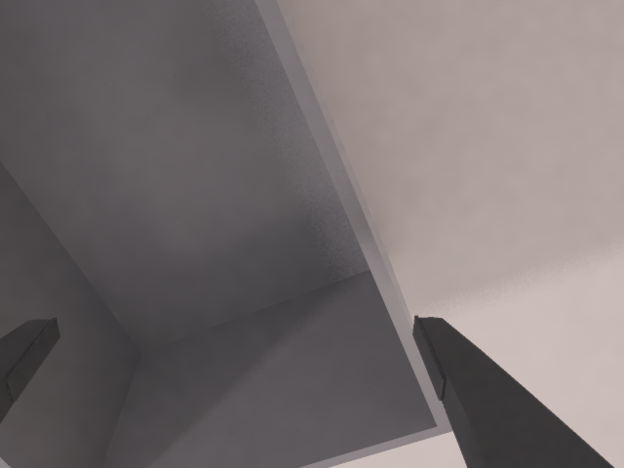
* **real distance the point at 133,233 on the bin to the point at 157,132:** 0.044 m
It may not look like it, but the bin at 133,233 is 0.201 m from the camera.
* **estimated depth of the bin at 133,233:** 0.201 m
